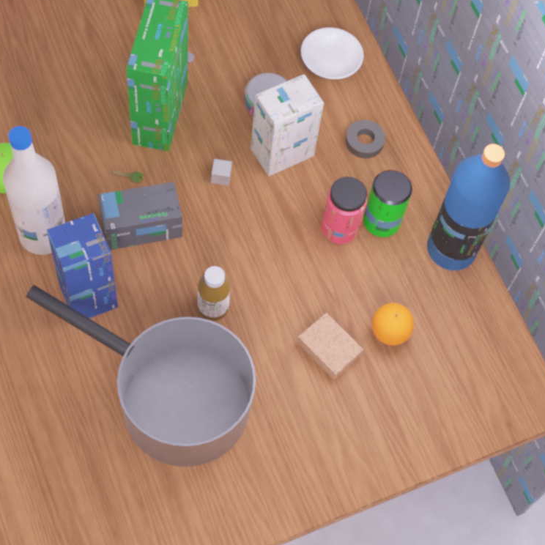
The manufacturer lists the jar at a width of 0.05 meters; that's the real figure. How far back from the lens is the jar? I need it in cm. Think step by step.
Physical size ≈ 5.0 cm (given)
Edges: (325, 205), (362, 214)
Size in the image = √((362 - 325)² + (214 - 205)²) = 38 px
Focal length ≈ 1160 px
Depth = focal length · physical size / size in the image = 1160 · 5.0 / 38 = 152.6 cm
